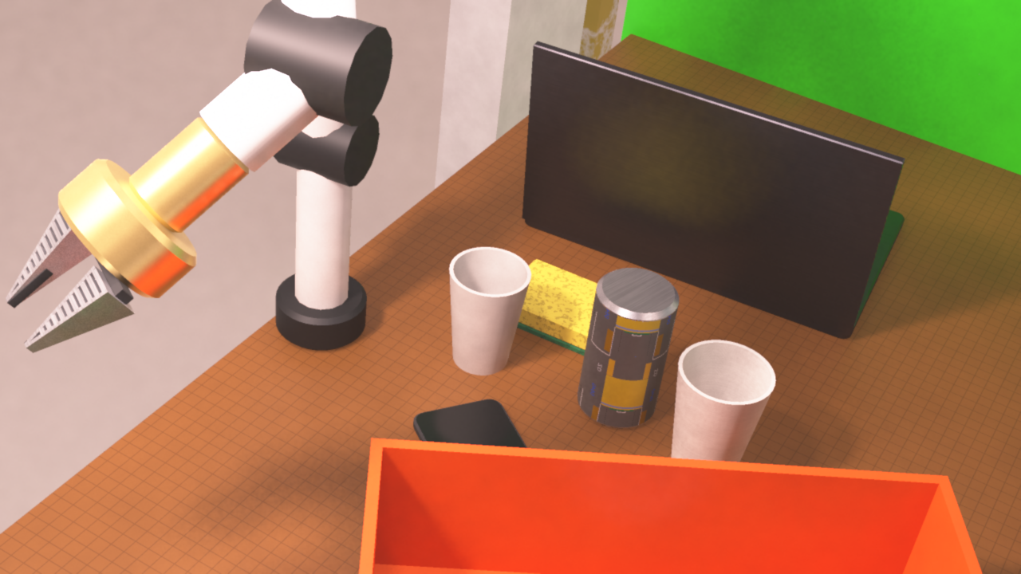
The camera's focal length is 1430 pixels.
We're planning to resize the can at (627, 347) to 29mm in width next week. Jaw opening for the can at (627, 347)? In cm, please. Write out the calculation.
Depth ≈ 113.8 cm
Endpoints: (587, 340), (666, 355)
Size in pixels = √((666 - 587)² + (355 - 340)²) = 80 px
True size = depth × size in pixels / focal length = 113.8 × 80 / 1430 = 6.4 cm
